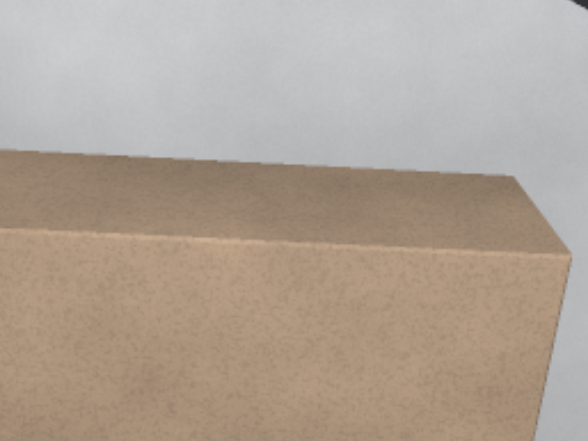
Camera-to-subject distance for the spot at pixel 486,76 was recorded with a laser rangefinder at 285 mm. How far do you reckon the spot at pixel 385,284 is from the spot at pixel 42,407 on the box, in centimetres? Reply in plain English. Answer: 9.2 centimeters
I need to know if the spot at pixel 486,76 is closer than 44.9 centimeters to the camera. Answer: Yep.
